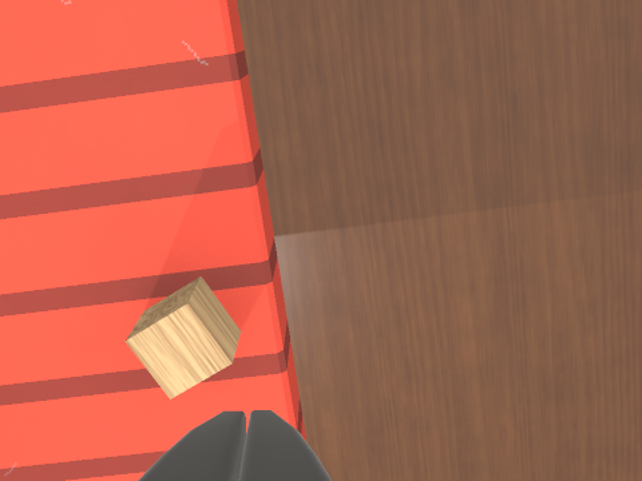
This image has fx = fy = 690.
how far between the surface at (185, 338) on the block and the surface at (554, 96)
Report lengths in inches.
38.7 in
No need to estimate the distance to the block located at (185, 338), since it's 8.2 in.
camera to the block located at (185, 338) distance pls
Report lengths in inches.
8.2 in
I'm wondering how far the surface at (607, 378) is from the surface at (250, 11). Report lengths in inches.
33.8 in
